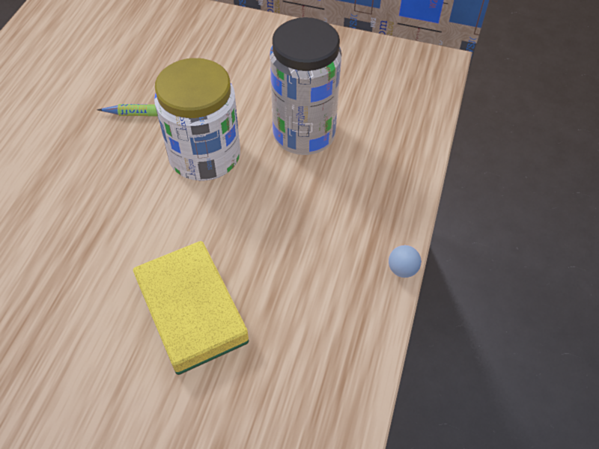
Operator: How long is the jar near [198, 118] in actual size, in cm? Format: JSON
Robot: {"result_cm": 13.1}
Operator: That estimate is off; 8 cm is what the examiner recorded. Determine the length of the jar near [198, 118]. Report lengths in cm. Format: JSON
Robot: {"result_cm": 8}
